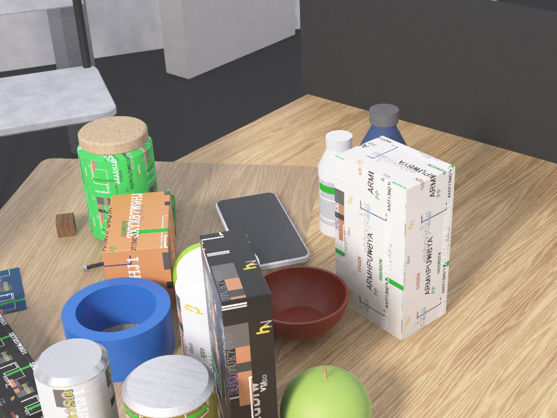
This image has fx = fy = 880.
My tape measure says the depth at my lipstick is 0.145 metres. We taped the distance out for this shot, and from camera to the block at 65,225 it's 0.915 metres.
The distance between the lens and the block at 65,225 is 0.915 metres.
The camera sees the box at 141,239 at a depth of 0.782 metres.
